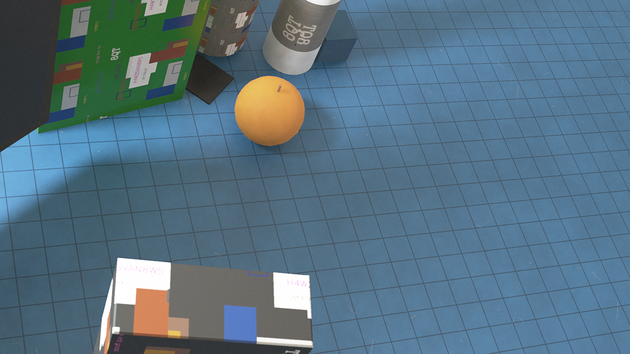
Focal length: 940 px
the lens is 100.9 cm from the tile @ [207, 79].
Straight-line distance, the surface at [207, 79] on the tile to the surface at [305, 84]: 11.3 cm.
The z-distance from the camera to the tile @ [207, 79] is 100.9 cm.
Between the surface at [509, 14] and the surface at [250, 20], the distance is 39 cm.
